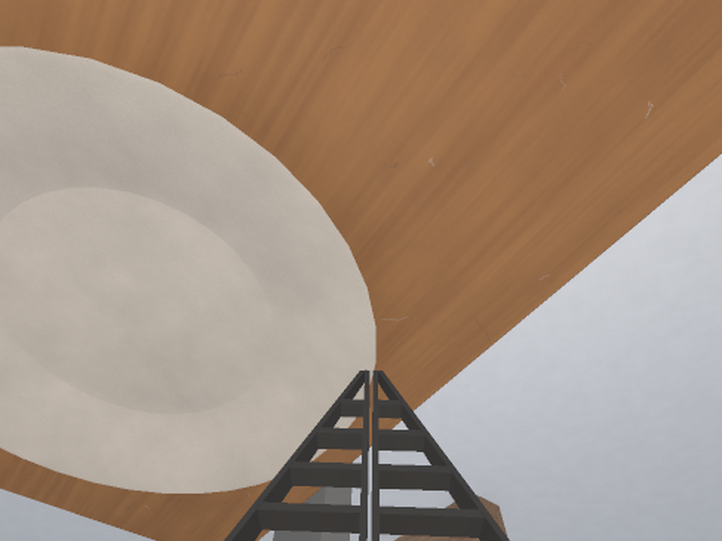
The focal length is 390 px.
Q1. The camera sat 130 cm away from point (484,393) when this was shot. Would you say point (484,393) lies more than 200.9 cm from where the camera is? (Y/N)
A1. N

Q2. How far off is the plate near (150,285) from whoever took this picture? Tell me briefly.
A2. Depth: 16.3 cm.

